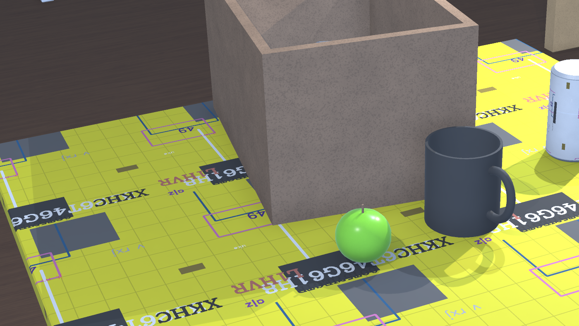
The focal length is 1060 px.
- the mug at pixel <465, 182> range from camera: 1.2 meters
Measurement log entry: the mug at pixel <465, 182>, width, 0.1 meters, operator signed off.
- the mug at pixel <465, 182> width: 0.1 meters
